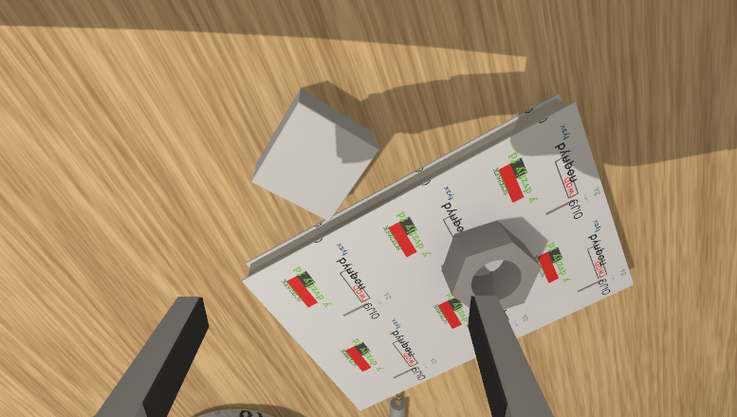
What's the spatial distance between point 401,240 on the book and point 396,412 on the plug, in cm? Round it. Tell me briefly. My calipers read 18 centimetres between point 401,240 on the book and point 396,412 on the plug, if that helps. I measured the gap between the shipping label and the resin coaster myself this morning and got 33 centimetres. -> It's 18 centimetres, as stated.
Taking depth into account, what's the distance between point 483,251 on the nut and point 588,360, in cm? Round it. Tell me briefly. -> Straight line: 21 centimetres.
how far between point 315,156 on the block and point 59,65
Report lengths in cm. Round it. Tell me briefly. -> It comes to 15 centimetres.
